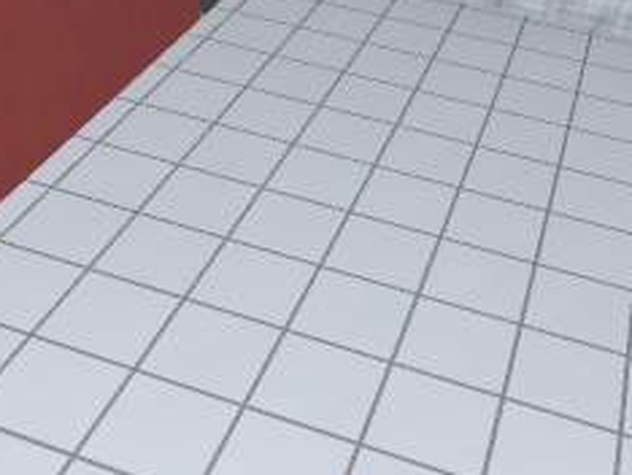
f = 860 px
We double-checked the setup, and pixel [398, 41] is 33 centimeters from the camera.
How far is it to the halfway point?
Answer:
That would be 16.5 centimeters.
